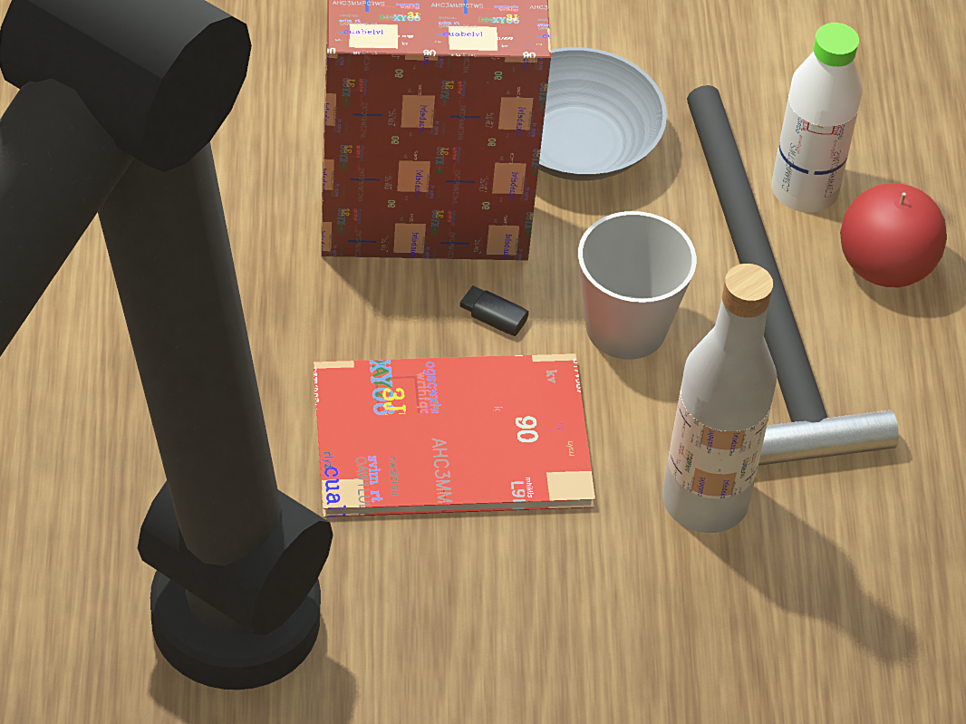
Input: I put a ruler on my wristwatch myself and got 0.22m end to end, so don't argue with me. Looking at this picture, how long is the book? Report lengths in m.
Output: 0.18m
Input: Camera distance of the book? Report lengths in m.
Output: 2.15m
